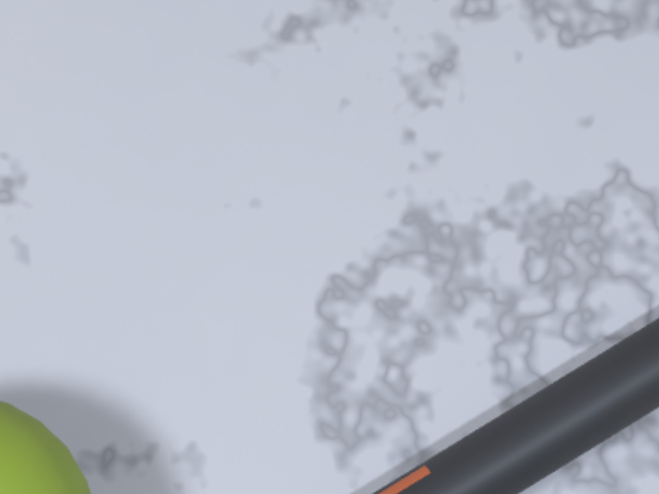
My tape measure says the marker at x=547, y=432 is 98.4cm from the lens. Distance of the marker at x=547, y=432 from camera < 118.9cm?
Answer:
yes
